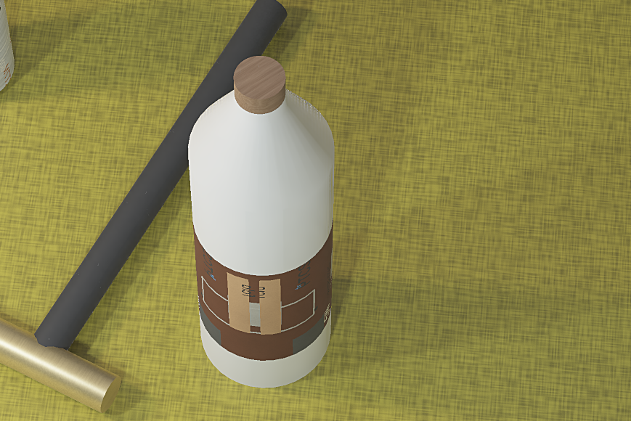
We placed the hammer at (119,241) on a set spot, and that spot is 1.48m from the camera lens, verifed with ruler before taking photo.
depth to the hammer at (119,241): 1.48m
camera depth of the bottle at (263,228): 1.31m
